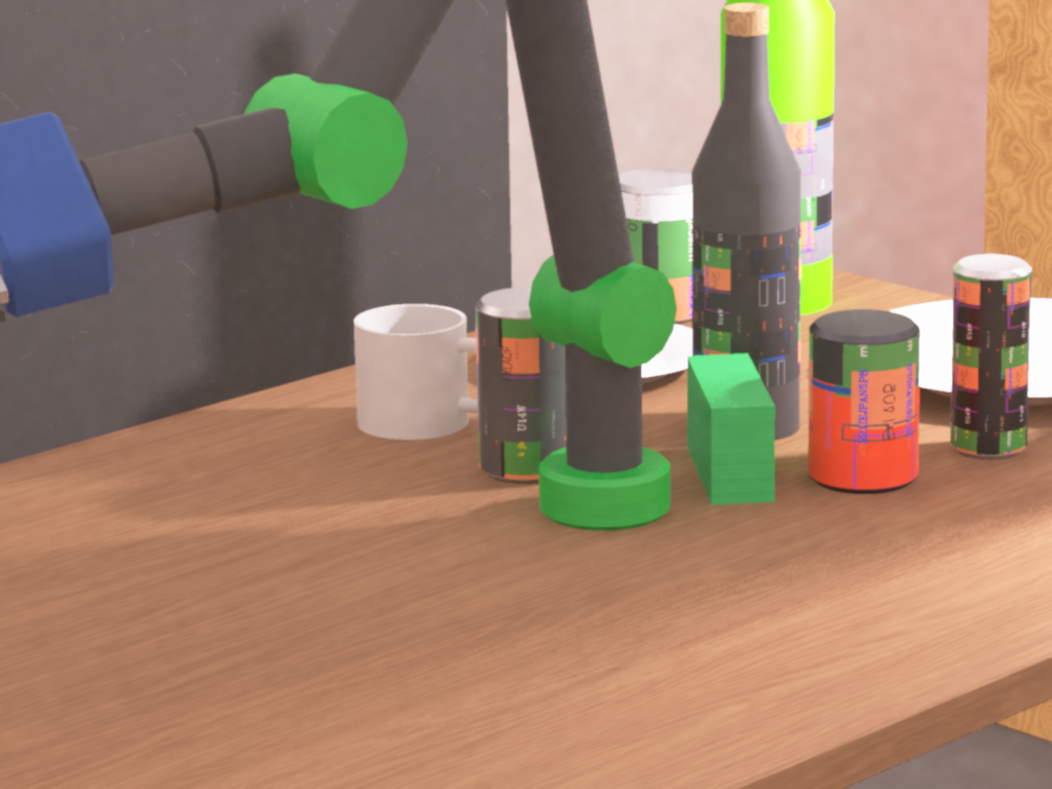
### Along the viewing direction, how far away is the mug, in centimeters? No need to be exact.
256 centimetres

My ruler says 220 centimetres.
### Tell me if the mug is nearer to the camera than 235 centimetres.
yes

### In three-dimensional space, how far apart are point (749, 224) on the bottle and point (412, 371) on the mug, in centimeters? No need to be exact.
22 centimetres

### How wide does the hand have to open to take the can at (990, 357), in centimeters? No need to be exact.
4 centimetres

